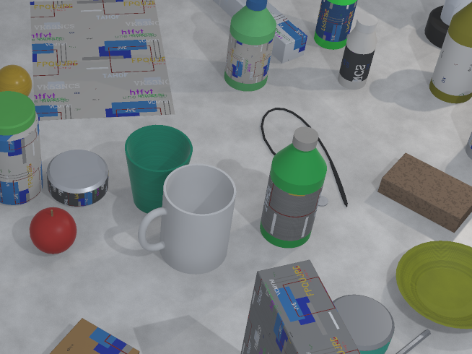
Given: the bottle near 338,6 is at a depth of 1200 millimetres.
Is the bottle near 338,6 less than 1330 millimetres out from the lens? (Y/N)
Y

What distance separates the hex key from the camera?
The depth is 949 millimetres.

